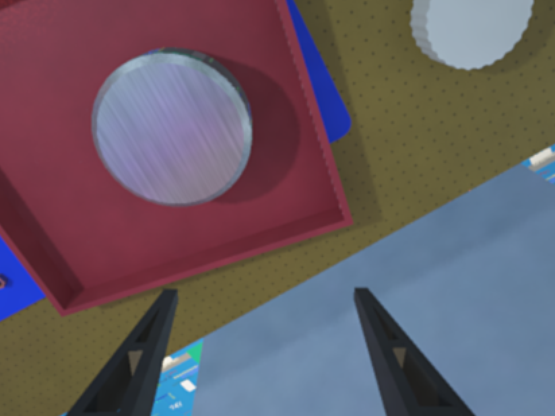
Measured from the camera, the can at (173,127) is 222 millimeters away.
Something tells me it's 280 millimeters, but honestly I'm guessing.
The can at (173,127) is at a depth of 222 millimeters.
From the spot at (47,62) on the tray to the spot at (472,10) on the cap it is 230 millimeters.
